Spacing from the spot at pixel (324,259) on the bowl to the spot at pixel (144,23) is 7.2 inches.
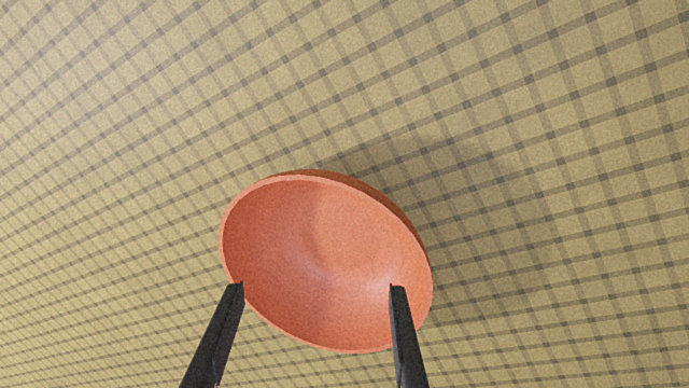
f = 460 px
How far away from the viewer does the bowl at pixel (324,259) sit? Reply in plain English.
12.3 inches.
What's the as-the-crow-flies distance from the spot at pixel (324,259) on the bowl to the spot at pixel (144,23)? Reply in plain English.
That's given as 7.2 inches.
